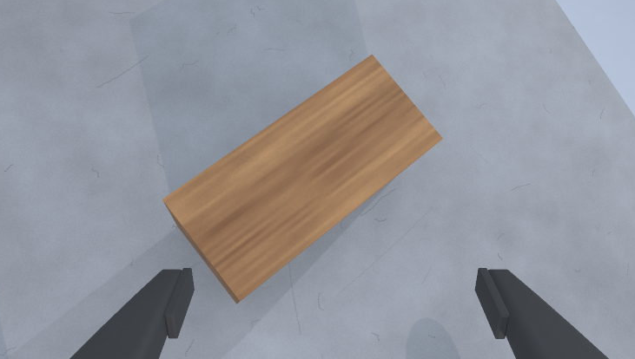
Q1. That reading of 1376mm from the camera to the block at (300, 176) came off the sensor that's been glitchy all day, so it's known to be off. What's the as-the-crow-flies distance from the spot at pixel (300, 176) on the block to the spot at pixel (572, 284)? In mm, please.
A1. 191

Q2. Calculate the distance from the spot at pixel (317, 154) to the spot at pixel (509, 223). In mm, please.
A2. 147

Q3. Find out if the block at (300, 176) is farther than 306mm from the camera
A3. No

